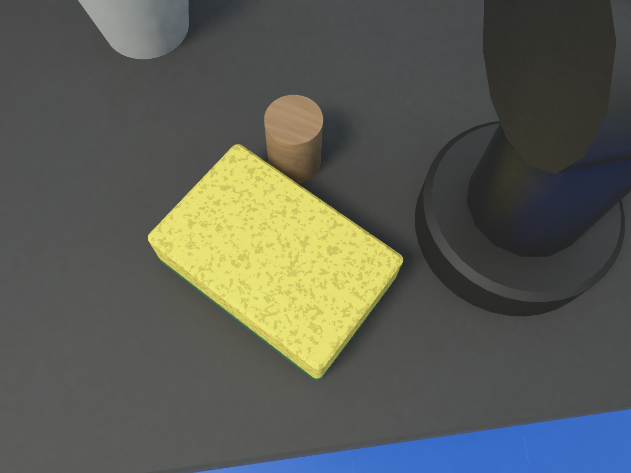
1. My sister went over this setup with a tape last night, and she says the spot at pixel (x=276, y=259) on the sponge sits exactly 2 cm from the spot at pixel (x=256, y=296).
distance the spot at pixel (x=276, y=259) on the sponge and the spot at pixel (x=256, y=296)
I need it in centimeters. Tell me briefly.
It's 2 centimetres, as stated.
